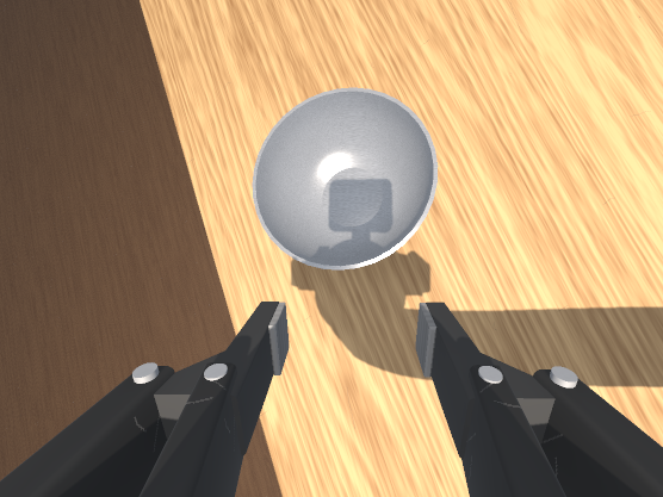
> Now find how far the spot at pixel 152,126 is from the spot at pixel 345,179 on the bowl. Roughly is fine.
approx. 129 centimeters
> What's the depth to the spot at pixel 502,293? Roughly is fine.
approx. 24 centimeters
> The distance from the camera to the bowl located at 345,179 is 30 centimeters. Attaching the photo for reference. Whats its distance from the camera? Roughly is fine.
30 centimeters
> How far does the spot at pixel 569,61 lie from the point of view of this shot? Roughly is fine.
approx. 27 centimeters
